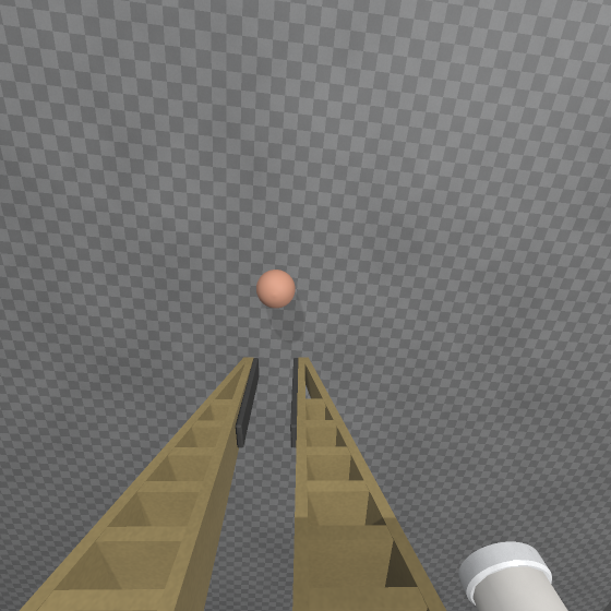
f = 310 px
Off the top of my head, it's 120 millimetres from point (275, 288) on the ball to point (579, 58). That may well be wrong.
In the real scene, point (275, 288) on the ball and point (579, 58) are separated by 214 millimetres, point to point.
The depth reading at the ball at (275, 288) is 189 millimetres.
